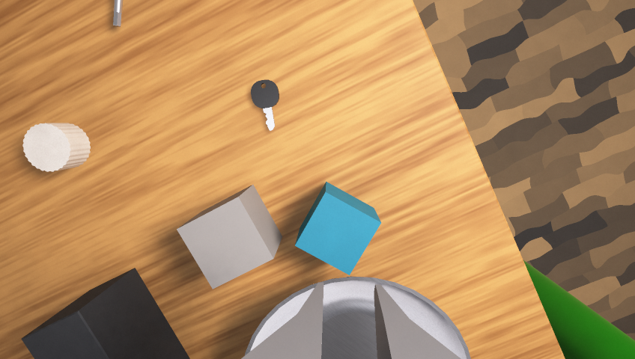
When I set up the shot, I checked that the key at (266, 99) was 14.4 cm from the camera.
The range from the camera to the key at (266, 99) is 14.4 cm.
